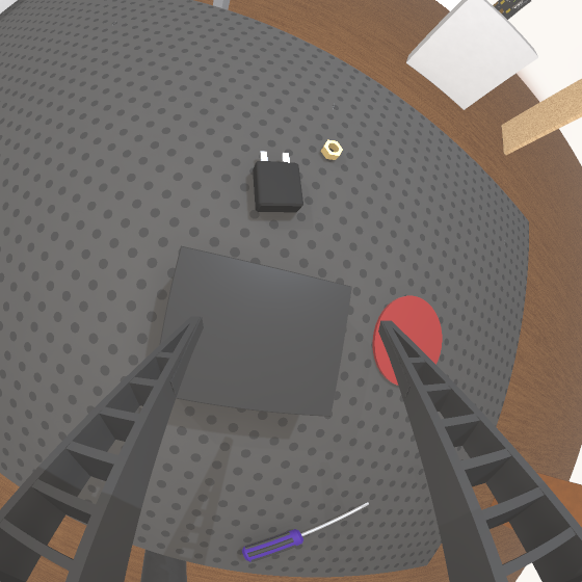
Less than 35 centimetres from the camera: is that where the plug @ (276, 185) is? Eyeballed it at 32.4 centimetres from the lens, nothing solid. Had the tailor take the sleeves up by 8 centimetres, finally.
yep
